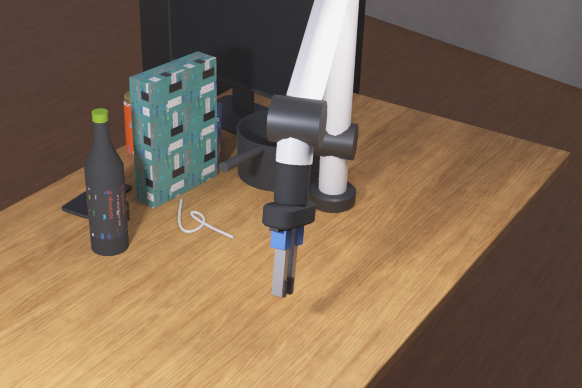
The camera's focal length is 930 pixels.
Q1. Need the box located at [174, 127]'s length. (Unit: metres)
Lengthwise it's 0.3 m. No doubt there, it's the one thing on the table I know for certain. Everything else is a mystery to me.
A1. 0.3

